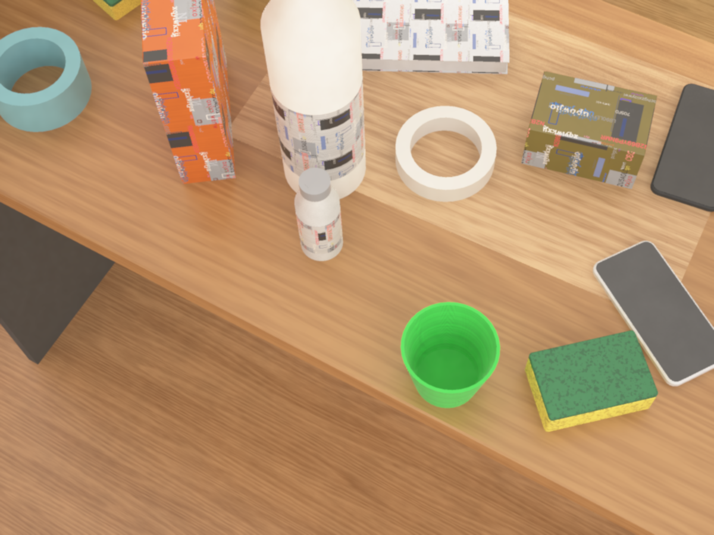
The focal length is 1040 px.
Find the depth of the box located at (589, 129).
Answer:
Approximately 41.5 inches.
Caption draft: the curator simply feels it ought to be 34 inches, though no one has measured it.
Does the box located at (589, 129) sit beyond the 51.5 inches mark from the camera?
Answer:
No.
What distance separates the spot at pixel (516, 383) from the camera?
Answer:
Approximately 39.3 inches.
